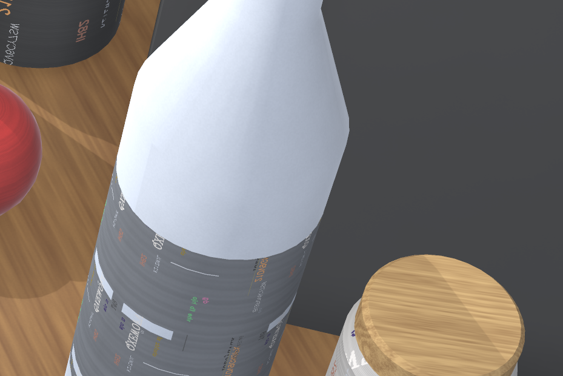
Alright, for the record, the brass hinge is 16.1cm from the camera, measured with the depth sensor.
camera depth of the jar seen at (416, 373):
83.4cm.
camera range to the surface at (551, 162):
94.3cm.
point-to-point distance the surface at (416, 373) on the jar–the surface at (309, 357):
18.7cm.
